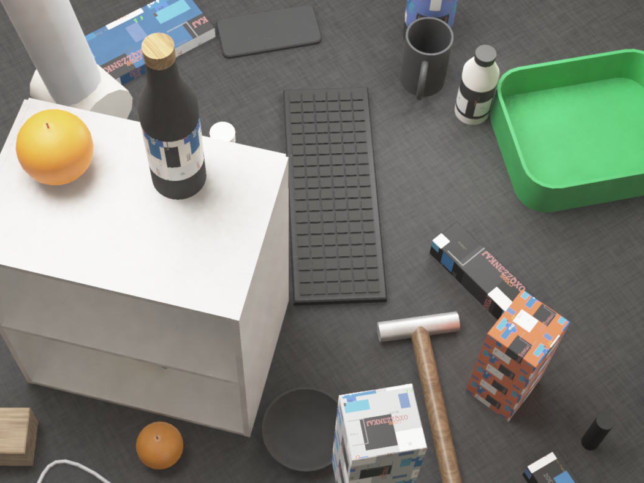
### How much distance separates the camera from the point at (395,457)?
~1082 millimetres

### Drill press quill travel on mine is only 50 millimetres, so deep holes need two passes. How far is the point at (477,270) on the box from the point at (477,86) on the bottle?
~273 millimetres

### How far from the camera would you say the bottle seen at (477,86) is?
~1669 millimetres

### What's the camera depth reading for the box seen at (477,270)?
~1594 millimetres

